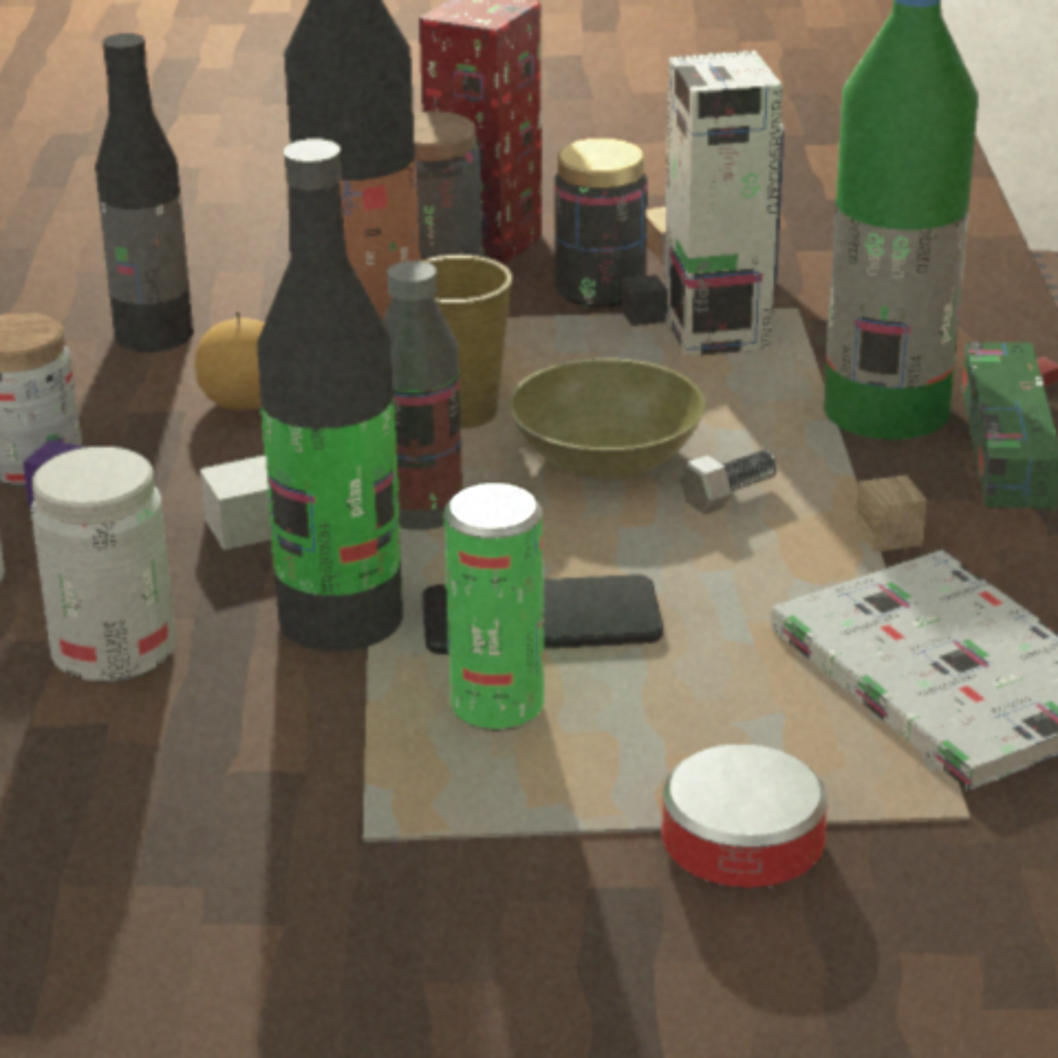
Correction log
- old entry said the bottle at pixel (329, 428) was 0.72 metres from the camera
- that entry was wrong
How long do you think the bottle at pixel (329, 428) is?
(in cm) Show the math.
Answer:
Depth ≈ 131.7 cm
Edge pixels: (307, 141), (346, 649)
Span in the image = √((346 − 307)² + (649 − 141)²) = 509 px
Focal length ≈ 2330 px
Actual span = depth × span in the image / focal length = 131.7 × 509 / 2330 = 28.8 cm
